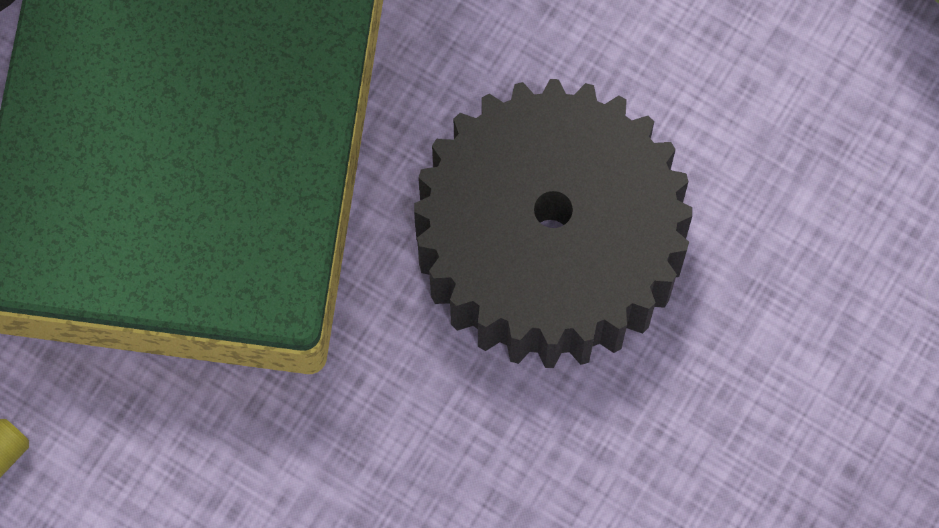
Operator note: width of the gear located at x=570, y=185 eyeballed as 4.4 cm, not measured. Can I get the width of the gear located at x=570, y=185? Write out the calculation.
Distance ~ 46.7 cm
Endpoints: (414, 203), (688, 242)
Size in pixels = sqrt((688 - 414)**2 + (242 - 203)**2) = 277 px
Focal length ~ 2420 px
Real size = distance * size in pixels / focal length = 46.7 * 277 / 2420 = 5.3 cm
